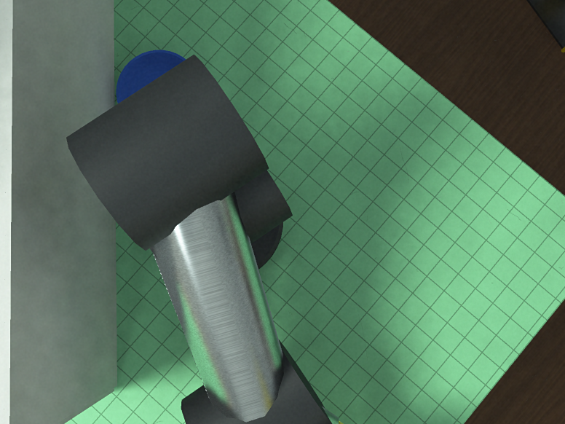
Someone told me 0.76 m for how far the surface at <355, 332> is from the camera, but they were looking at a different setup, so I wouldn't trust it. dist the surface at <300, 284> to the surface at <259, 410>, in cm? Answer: Approximately 18.7 cm
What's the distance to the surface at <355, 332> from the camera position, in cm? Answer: Approximately 73.9 cm
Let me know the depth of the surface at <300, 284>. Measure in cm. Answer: Approximately 74.4 cm
